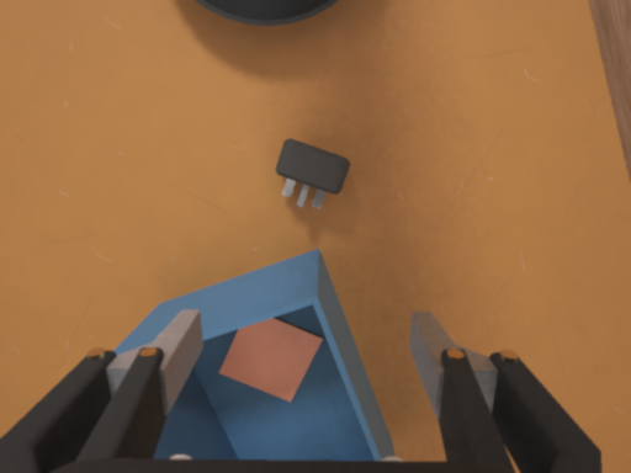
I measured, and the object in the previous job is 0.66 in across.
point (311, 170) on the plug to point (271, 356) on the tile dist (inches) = 6
